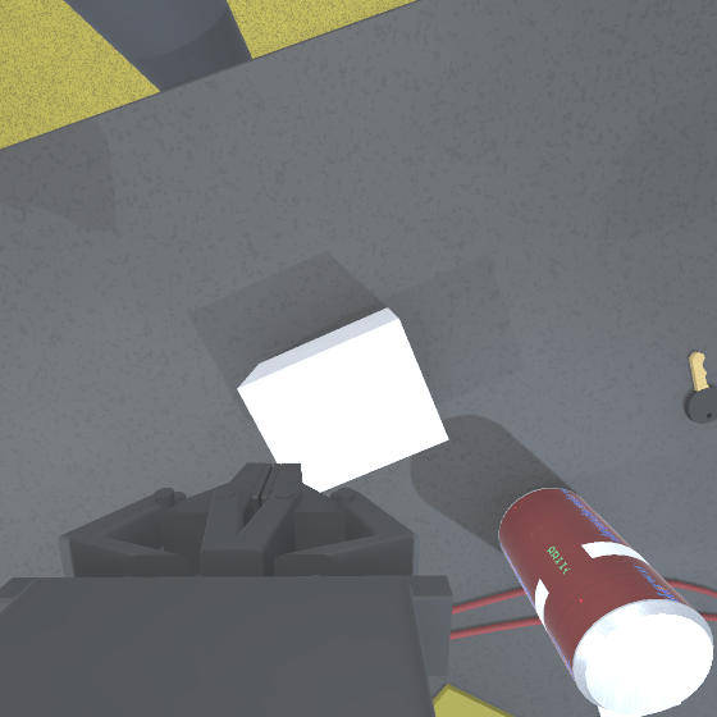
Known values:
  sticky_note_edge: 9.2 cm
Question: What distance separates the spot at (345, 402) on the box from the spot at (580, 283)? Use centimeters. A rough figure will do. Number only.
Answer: 18

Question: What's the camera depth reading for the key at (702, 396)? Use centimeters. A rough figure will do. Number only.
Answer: 28

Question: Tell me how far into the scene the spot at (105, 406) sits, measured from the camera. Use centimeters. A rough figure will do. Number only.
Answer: 27

